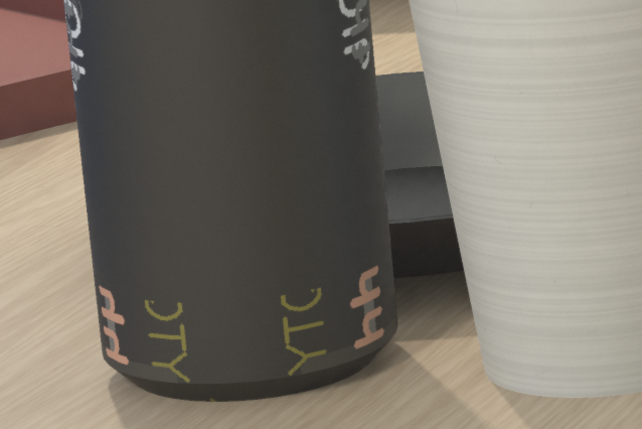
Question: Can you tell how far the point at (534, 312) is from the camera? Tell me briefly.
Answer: Relative to the camera, the point at (534, 312) sits at a depth of 814 millimeters.

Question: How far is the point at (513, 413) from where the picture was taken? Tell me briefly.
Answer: The point at (513, 413) sits 811 millimeters from the camera.

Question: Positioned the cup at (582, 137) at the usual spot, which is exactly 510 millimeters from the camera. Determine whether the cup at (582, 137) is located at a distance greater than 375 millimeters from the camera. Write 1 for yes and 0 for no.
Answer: 1

